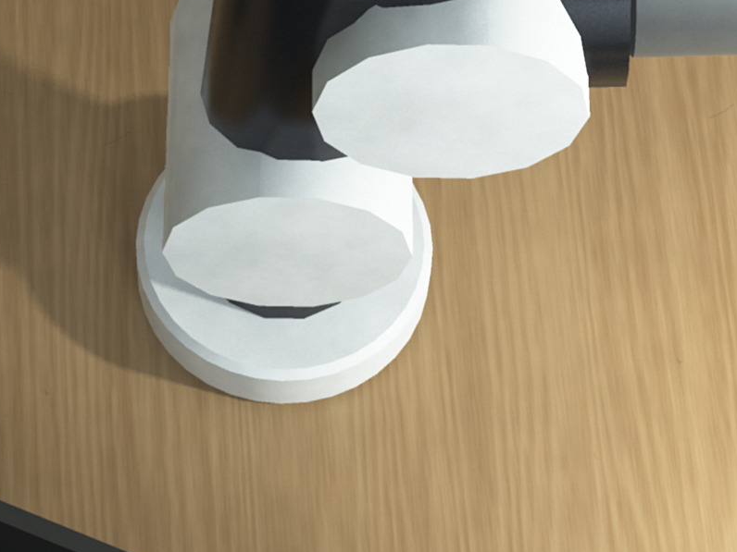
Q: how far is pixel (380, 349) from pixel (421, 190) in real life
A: ~10.9 cm
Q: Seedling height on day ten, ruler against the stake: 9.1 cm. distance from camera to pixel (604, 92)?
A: ~139.4 cm
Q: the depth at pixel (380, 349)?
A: ~129.1 cm
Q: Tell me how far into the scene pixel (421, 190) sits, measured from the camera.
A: ~136.4 cm
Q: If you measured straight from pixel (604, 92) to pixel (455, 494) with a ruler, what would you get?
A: ~23.4 cm
